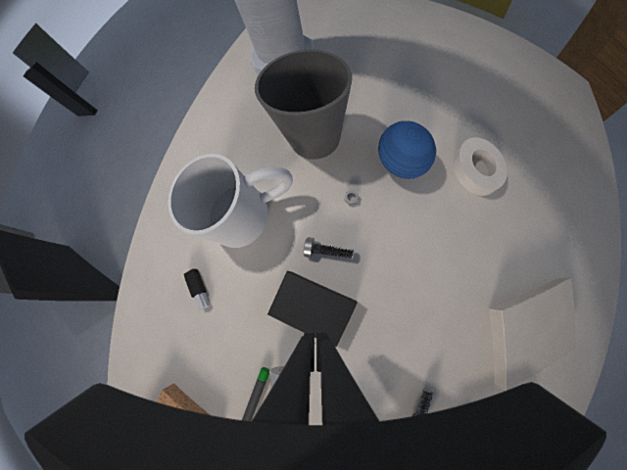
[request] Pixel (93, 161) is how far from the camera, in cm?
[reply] 125.6 centimetres
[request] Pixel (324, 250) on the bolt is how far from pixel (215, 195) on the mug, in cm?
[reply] 13.1 centimetres
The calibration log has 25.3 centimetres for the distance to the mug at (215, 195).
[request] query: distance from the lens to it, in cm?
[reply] 25.3 centimetres
